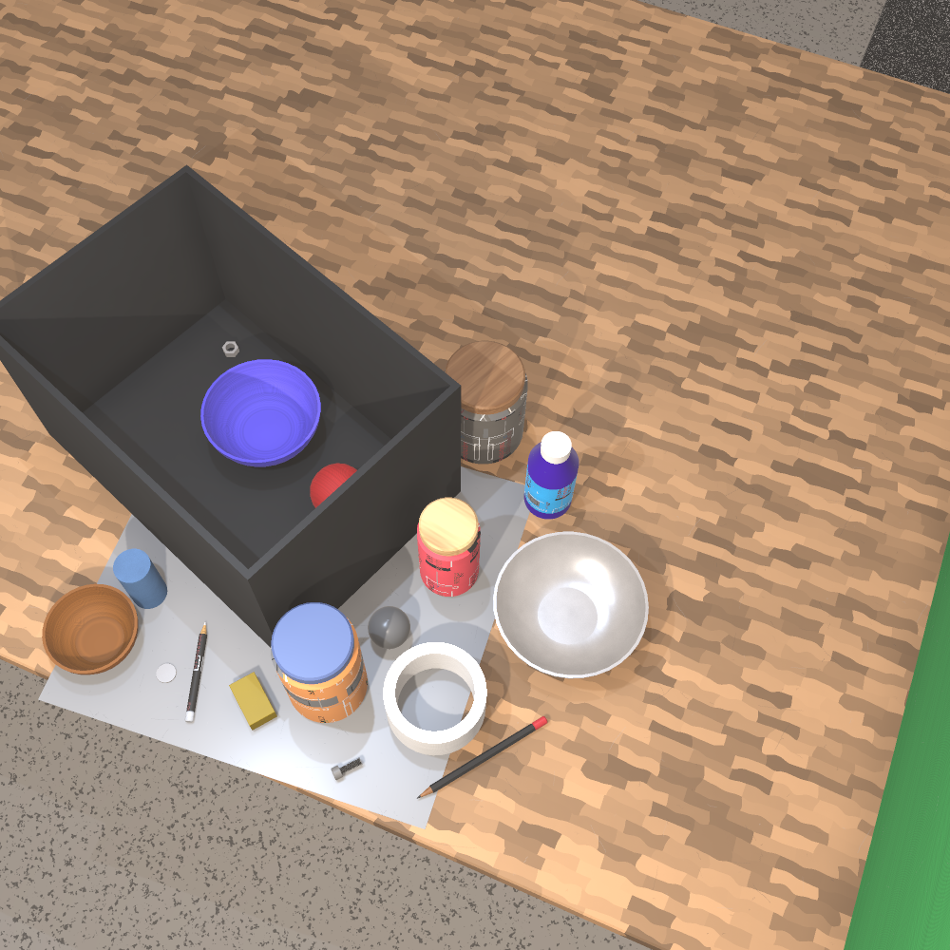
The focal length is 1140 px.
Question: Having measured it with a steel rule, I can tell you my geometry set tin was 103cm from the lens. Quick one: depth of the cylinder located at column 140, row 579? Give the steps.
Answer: True span ≈ 3.4 cm
Edges: (125, 589), (155, 569)
Span in pixels = √((155 - 125)² + (589 - 569)²) = 36 px
Distance from the camera = focal length × true span / span in pixels = 1140 × 3.4 / 36 = 107.7 cm
